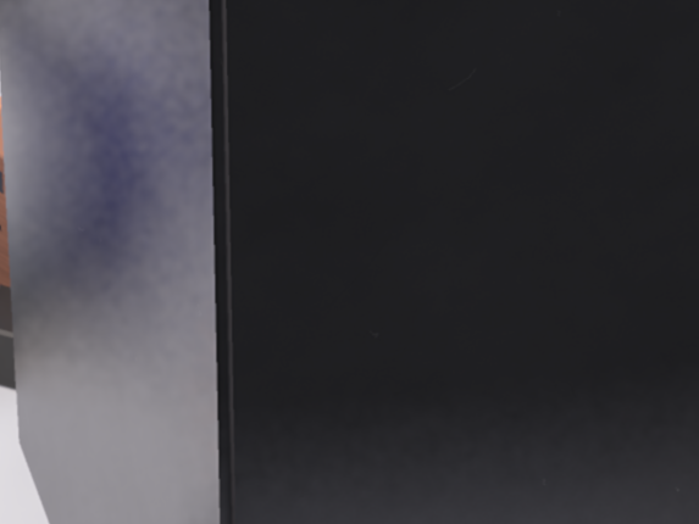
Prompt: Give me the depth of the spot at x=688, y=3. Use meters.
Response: 1.57

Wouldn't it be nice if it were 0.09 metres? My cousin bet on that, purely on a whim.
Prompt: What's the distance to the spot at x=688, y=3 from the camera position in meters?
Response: 1.57

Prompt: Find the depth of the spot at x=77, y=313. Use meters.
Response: 1.84

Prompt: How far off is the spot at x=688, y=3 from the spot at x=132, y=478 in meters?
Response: 0.32

